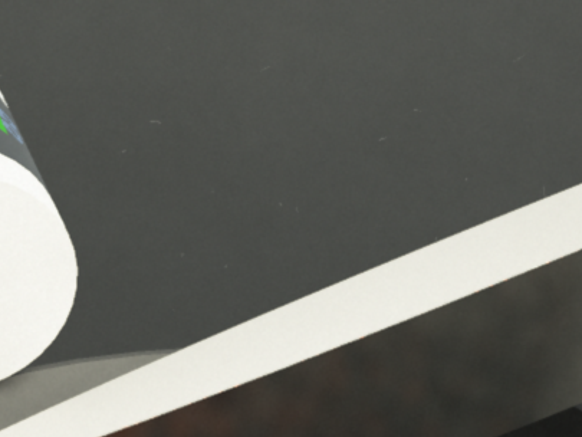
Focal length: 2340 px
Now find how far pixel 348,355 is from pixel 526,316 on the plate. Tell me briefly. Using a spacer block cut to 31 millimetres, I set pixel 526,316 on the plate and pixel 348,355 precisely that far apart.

I get 31 millimetres.

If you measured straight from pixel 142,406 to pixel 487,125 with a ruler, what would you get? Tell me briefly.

It comes to 249 millimetres.

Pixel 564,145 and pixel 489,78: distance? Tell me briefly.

It comes to 38 millimetres.

